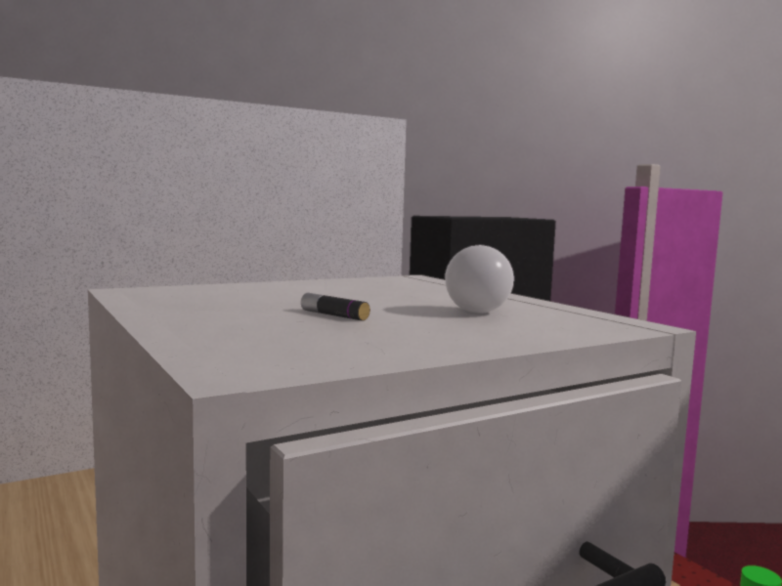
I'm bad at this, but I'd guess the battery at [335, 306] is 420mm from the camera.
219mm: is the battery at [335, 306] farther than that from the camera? yes
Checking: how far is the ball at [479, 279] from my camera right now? about 358mm
